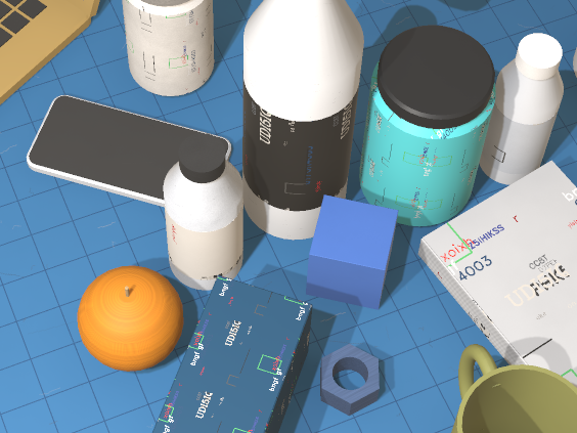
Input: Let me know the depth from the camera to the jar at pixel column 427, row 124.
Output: 0.962 m
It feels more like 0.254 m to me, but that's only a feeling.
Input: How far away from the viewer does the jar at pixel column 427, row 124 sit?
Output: 0.962 m
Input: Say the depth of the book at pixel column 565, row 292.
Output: 1.022 m
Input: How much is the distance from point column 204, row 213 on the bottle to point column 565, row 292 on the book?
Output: 0.262 m
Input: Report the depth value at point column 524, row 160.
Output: 1.065 m
